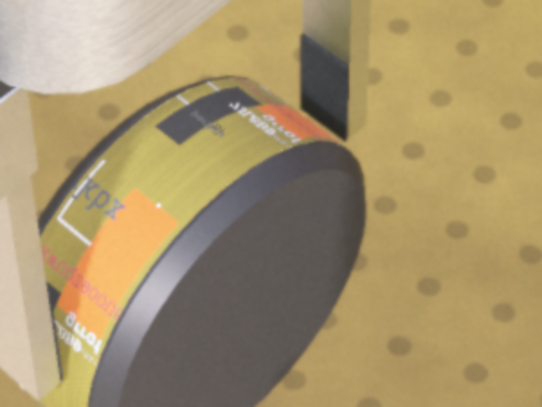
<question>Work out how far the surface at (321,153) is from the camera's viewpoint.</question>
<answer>about 520 mm</answer>
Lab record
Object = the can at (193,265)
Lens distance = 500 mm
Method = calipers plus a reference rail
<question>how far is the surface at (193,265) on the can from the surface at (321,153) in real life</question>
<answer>about 41 mm</answer>
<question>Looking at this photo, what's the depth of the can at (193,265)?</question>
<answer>500 mm</answer>
